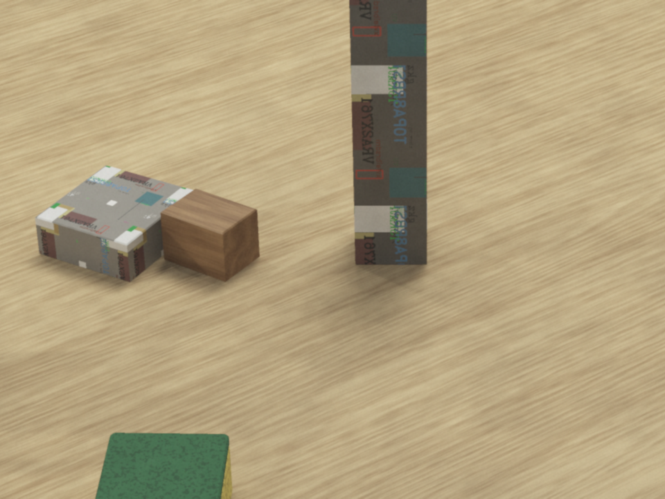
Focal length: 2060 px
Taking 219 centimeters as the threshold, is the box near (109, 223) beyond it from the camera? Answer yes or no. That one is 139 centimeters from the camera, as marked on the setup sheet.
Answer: No.
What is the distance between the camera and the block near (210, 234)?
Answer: About 137 centimeters.
